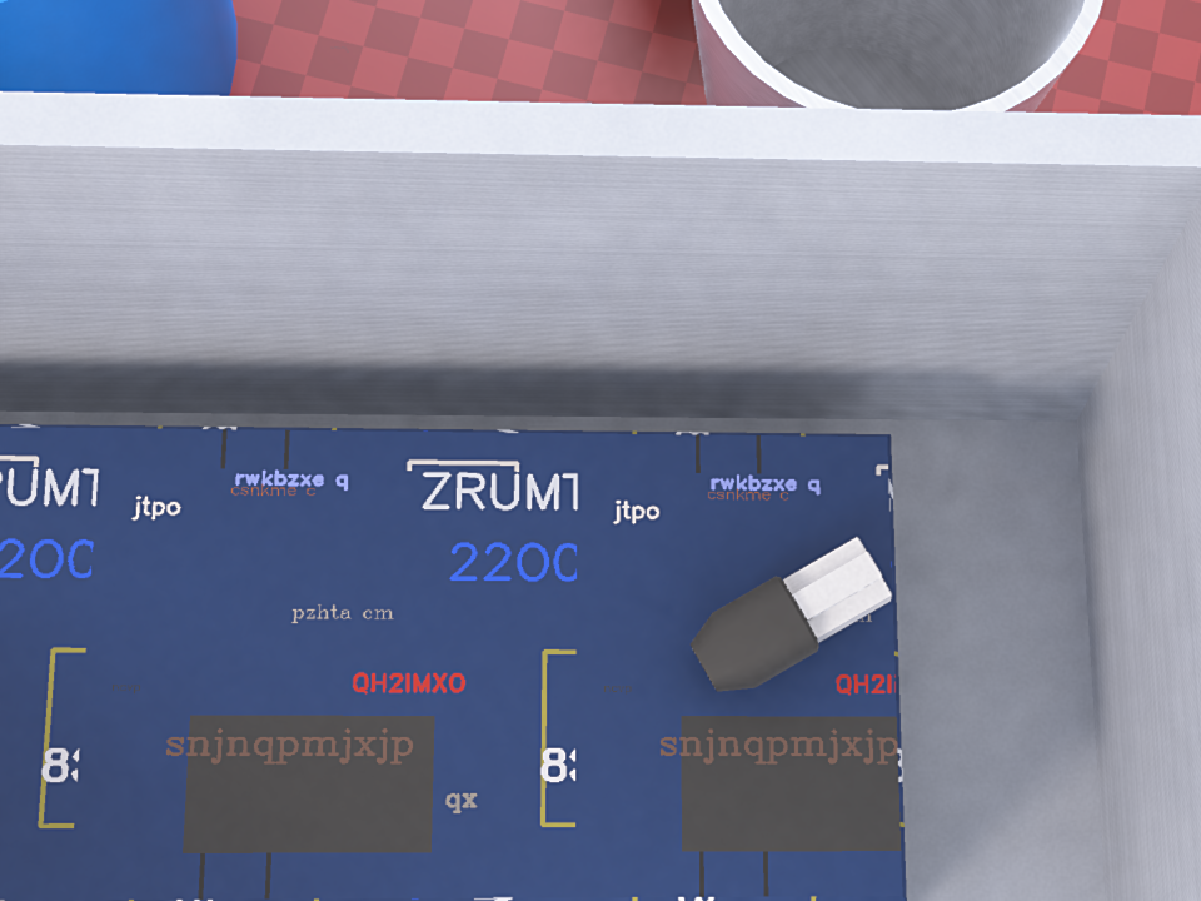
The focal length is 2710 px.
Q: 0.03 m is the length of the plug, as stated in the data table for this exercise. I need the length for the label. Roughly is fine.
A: 0.03 m
